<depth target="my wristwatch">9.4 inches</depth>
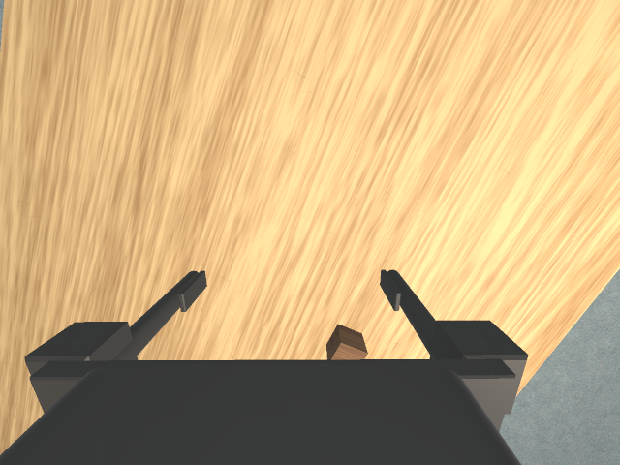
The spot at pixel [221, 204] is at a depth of 11 inches.
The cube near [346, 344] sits 11.2 inches from the camera.
